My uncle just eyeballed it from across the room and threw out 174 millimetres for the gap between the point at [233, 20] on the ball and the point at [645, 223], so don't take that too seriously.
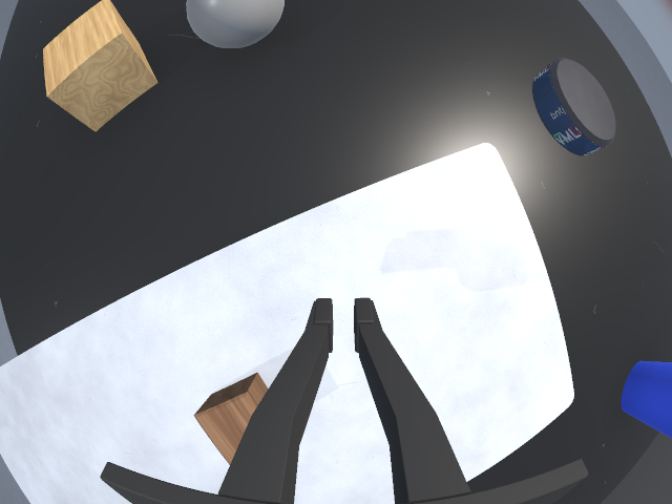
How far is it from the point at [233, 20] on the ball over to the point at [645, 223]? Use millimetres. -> 412 millimetres.
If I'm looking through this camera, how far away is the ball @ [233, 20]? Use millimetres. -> 135 millimetres.
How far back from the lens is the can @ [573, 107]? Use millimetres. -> 162 millimetres.
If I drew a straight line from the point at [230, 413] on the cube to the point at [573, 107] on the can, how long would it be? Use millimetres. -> 301 millimetres.
